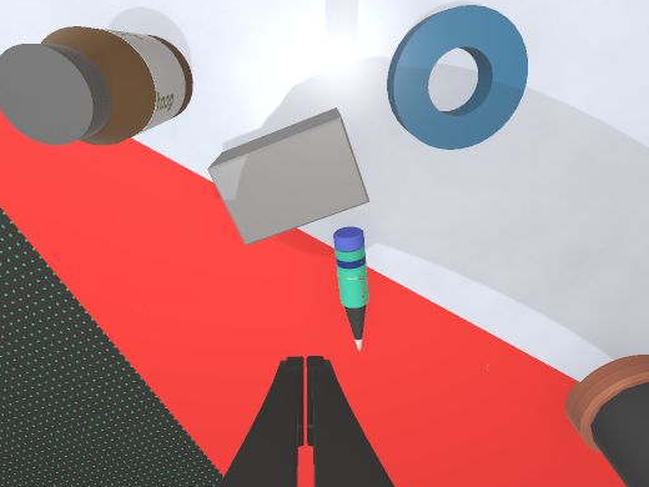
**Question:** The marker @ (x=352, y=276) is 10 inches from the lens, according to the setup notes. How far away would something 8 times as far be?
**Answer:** That would be 80 inches.

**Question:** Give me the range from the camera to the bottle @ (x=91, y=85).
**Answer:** The bottle @ (x=91, y=85) is at a depth of 5 inches.

